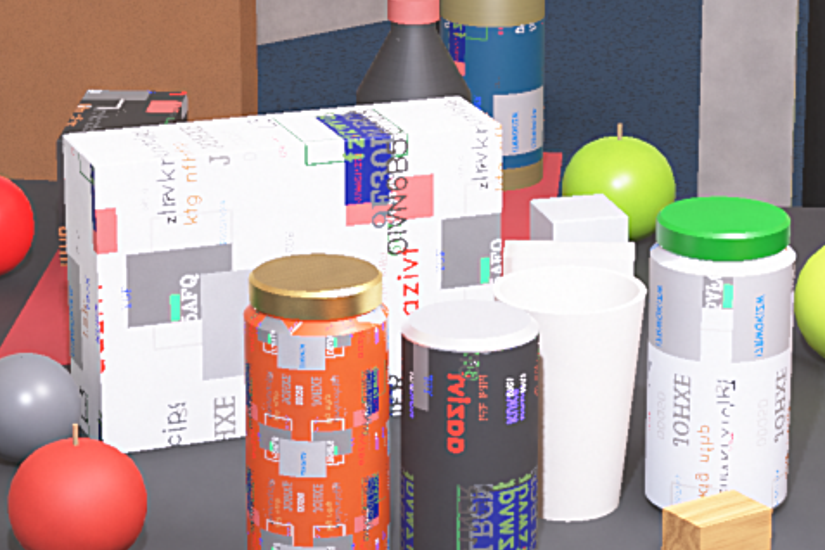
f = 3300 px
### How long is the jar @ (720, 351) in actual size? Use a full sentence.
Along its longest axis, the jar @ (720, 351) measures 0.5 feet.

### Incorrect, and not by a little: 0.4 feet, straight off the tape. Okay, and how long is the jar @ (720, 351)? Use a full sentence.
The overall length of the jar @ (720, 351) works out to 0.4 feet.

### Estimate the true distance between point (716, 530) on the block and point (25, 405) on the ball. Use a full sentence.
Taking depth into account, point (716, 530) on the block and point (25, 405) on the ball are 1 foot apart.

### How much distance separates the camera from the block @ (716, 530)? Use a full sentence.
The z-distance from the camera to the block @ (716, 530) is 4.4 feet.

